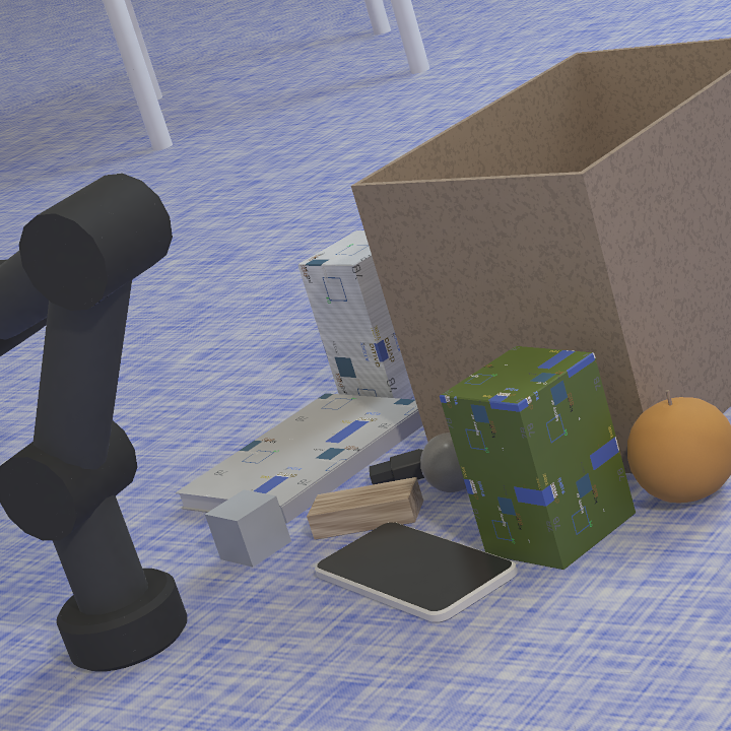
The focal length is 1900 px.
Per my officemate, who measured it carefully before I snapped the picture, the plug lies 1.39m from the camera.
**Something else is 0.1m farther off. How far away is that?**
That would be 1.49m.

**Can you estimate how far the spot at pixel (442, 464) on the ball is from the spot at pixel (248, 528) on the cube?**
It comes to 0.14m.

